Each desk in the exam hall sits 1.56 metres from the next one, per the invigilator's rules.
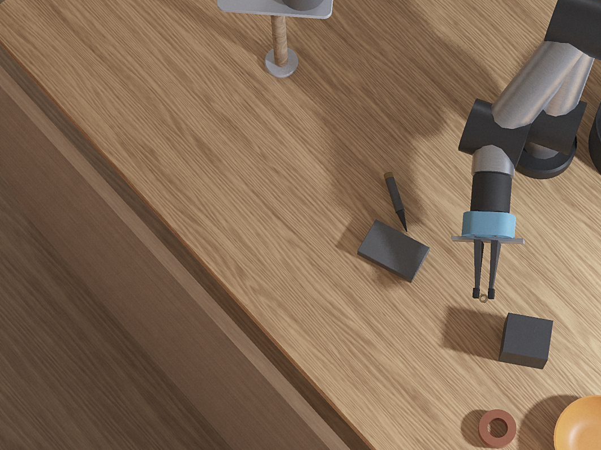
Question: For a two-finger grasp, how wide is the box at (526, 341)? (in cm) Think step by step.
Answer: Distance from the camera ≈ 238.7 cm
Opposite edges: (502, 336), (549, 345)
Size in pixels = √((549 − 502)² + (345 − 336)²) = 48 px
Focal length ≈ 1510 px
Real size = distance from the camera × size in pixels / focal length = 238.7 × 48 / 1510 = 7.6 cm
